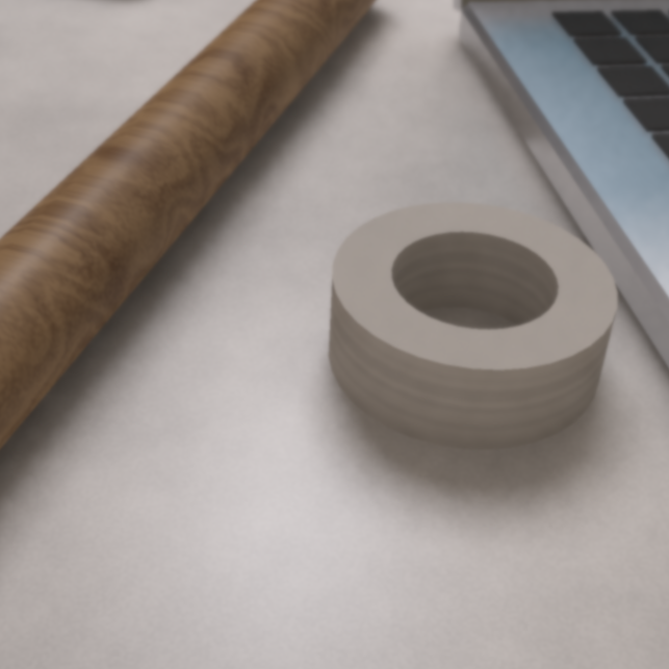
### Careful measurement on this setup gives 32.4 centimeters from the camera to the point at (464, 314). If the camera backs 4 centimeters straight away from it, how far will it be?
36.4 centimeters.

